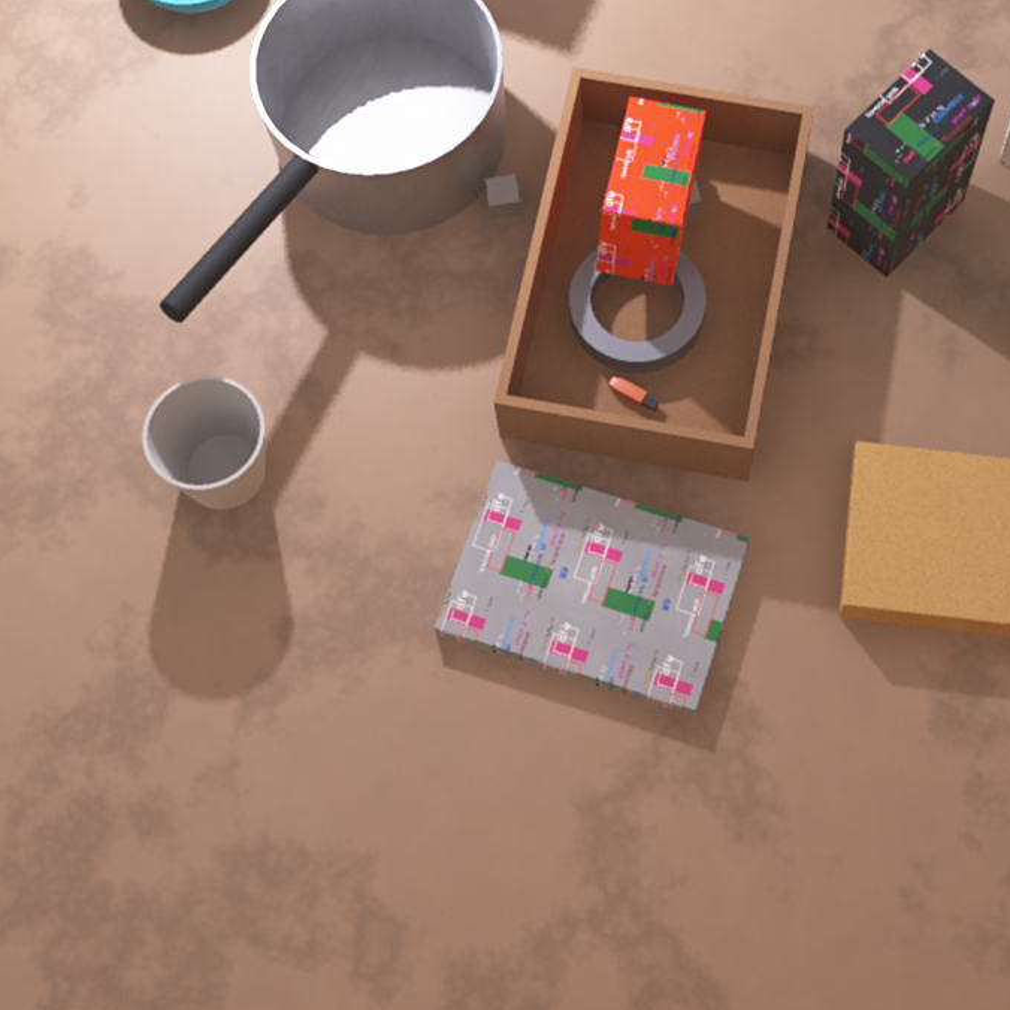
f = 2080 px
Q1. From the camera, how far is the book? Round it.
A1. Approximately 158 cm

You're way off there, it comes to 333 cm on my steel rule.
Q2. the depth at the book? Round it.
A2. 333 cm

